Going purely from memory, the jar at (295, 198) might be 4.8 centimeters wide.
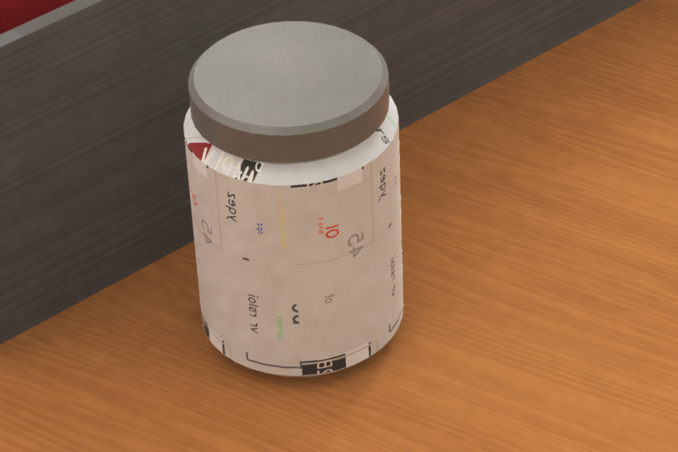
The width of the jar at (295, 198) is 7.1 centimeters.
